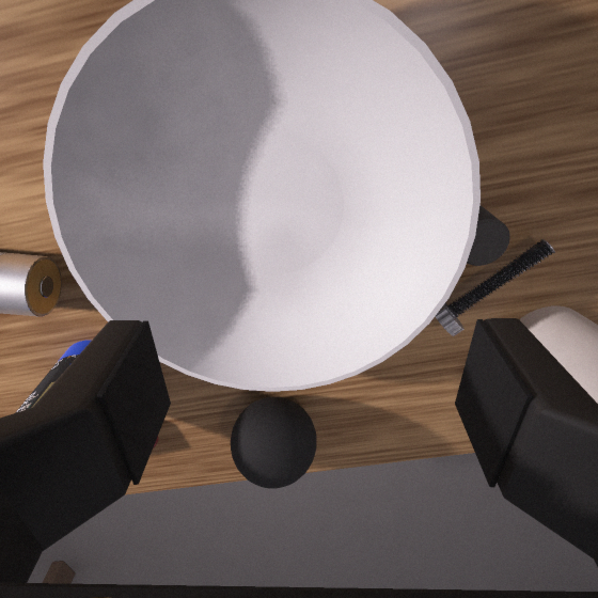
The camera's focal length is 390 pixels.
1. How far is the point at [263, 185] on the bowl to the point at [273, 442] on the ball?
0.146 m.
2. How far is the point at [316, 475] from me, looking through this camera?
1.476 m.
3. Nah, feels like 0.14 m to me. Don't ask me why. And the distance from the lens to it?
1.476 m.
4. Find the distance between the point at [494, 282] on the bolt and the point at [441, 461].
1.42 m.
